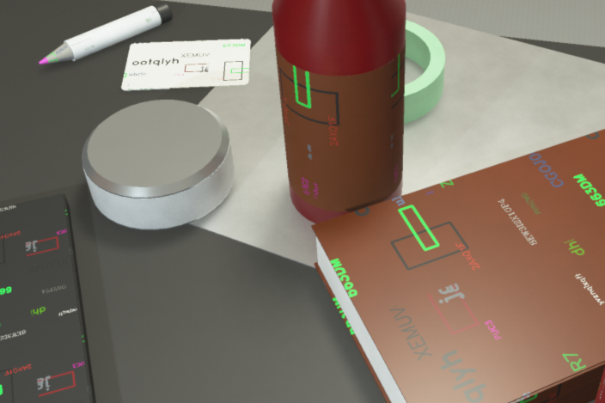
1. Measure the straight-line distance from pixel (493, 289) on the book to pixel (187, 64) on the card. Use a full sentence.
The segment joining pixel (493, 289) on the book and pixel (187, 64) on the card has a length of 302 millimetres.
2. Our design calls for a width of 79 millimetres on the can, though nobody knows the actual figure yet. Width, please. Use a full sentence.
The span of the can from edge to edge is 82 millimetres.
